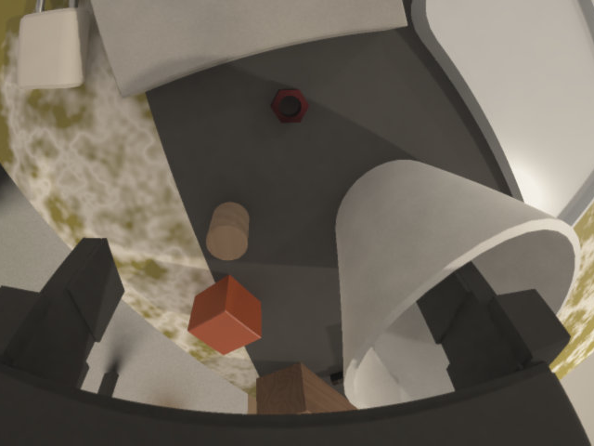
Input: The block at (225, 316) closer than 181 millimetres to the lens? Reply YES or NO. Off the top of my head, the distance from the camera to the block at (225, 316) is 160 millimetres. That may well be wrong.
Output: YES.
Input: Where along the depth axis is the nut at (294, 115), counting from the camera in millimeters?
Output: 110
